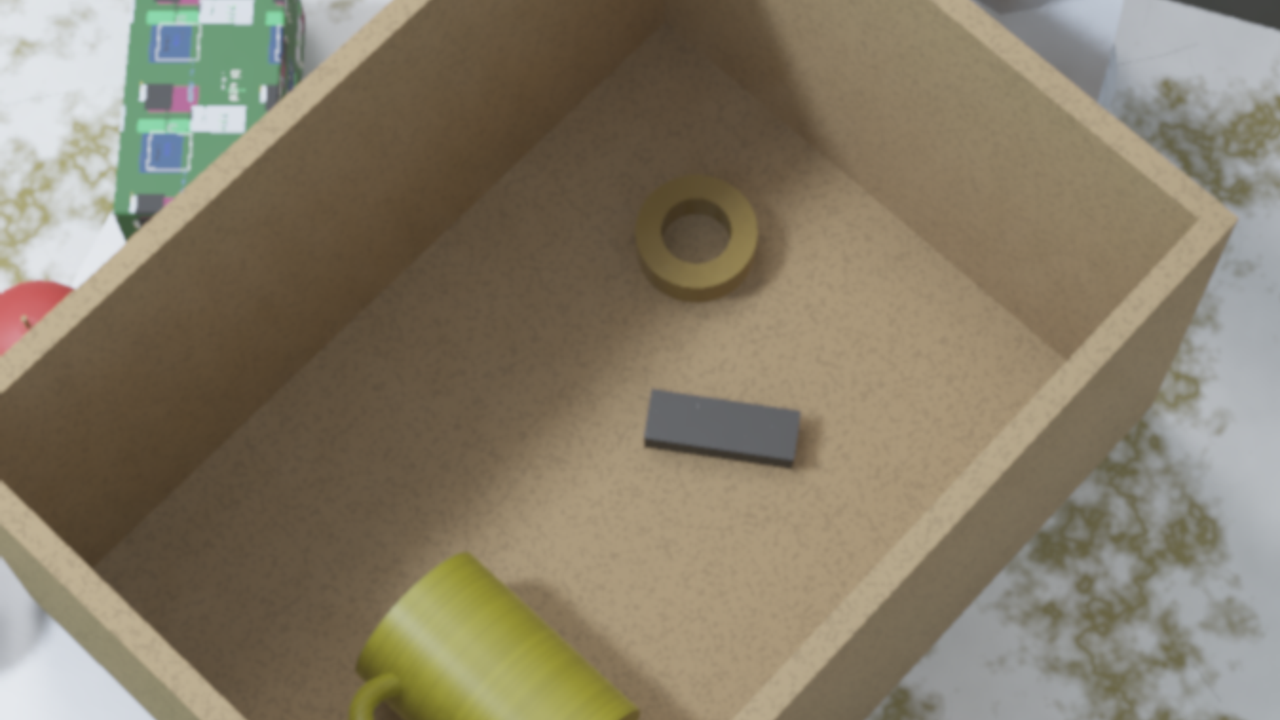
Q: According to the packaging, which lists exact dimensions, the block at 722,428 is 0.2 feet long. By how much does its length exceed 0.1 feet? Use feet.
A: 0.1 feet.
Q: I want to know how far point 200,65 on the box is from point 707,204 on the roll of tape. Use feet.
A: Roughly 0.7 feet.
